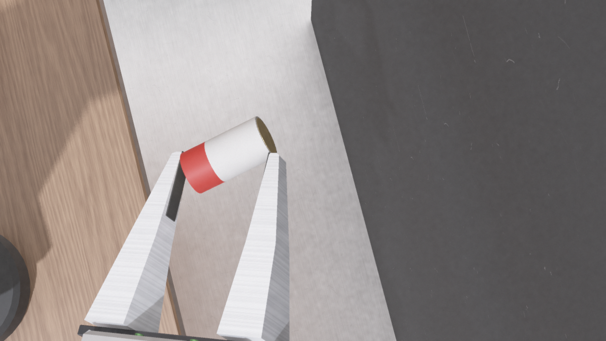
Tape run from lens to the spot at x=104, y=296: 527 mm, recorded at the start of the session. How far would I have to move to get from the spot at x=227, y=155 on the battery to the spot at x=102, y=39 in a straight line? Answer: 232 mm
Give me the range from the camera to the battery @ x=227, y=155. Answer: 539 mm
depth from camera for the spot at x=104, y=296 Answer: 527 mm
